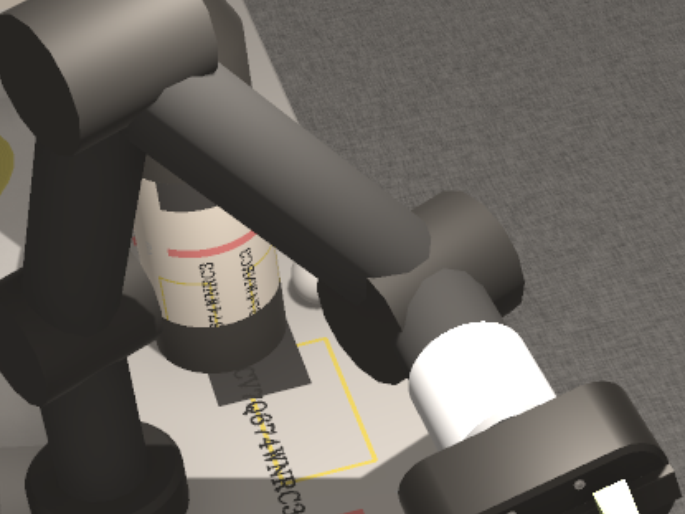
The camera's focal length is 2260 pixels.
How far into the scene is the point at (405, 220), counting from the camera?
about 1153 millimeters
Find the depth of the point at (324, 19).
about 3275 millimeters
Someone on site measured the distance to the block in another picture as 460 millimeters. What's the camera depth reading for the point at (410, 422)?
about 1414 millimeters
